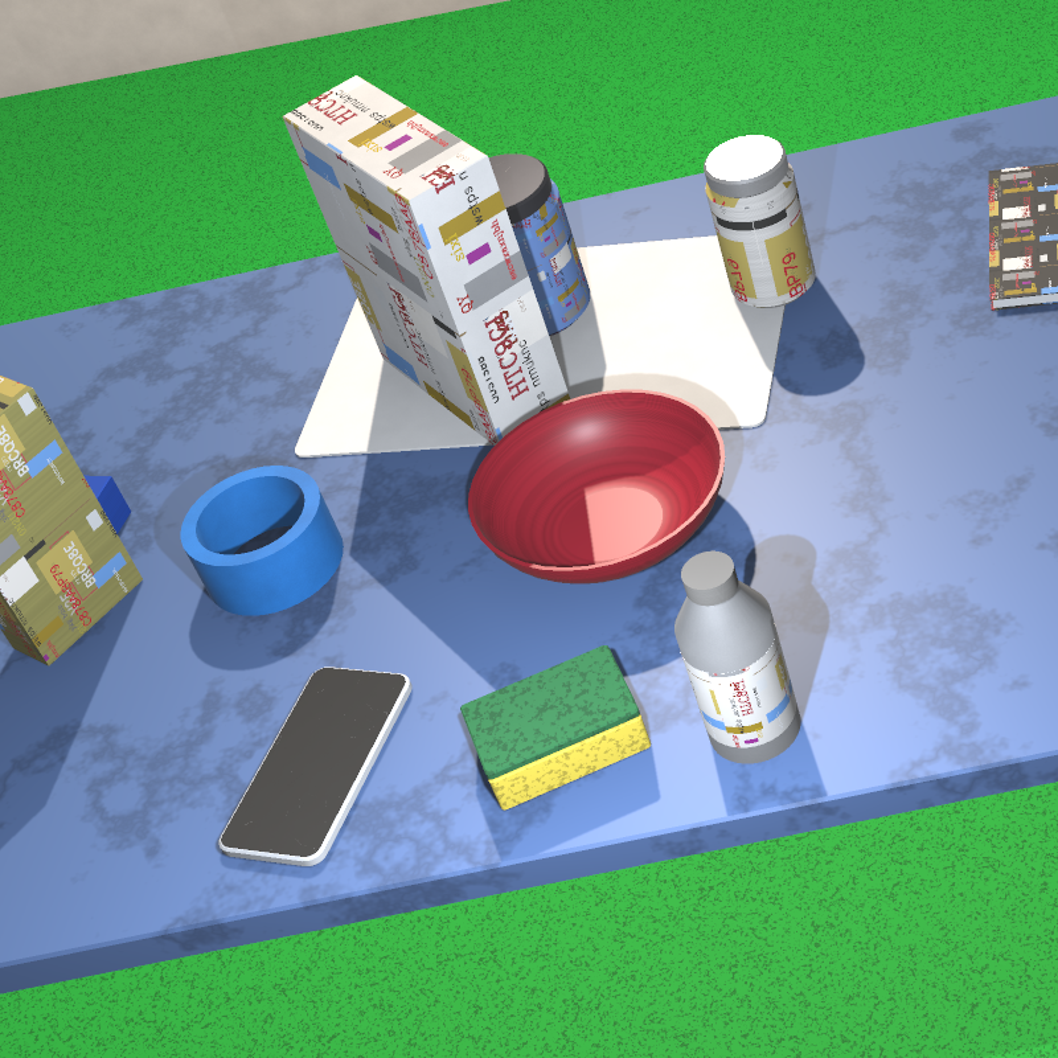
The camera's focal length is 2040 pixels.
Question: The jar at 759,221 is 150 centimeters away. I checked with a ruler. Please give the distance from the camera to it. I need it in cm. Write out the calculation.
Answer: Distance from the camera = 150.0 cm (your figure)
There's nothing to calculate: the depth is 150.0 cm.
